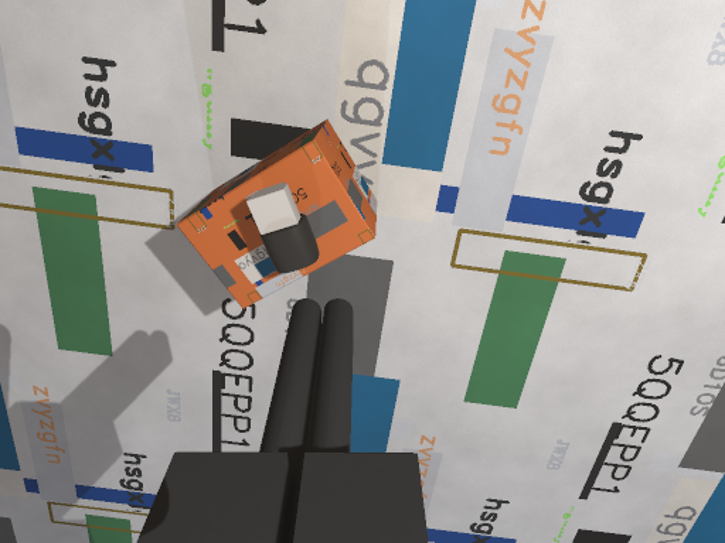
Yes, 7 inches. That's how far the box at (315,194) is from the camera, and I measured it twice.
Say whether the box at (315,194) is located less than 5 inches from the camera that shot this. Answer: no
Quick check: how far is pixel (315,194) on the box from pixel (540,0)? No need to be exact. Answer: 4 inches
